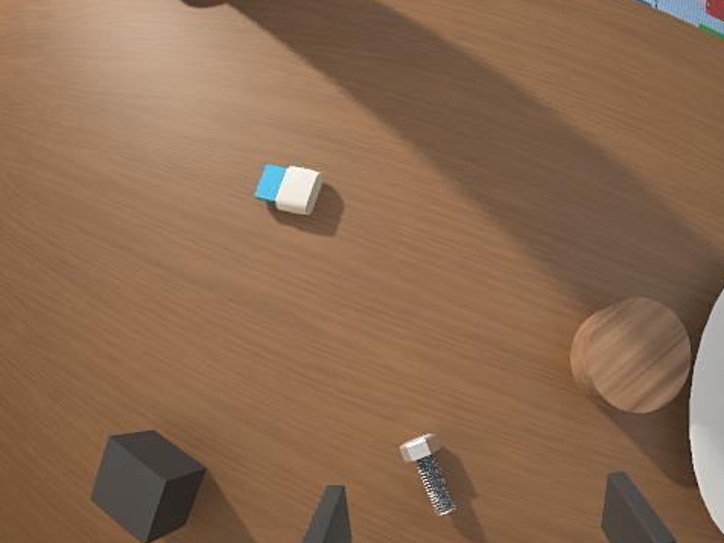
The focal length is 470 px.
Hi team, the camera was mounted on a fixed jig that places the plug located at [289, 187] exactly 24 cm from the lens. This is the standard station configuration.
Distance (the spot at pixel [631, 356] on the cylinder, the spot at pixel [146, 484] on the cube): 22.9 cm.
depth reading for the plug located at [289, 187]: 24 cm.
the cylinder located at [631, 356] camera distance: 17.2 cm.
